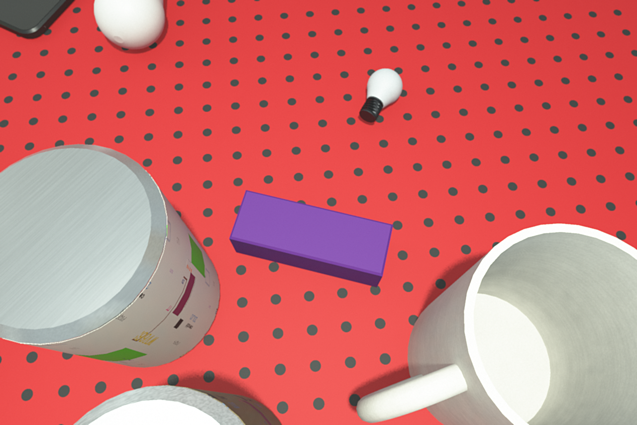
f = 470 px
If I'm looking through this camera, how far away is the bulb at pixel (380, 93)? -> Around 11.6 inches
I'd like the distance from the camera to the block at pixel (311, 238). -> Around 9.8 inches
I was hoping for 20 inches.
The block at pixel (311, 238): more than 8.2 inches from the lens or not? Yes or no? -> Yes
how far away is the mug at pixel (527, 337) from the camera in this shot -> Around 10 inches
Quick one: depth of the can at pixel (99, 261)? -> Around 6.2 inches
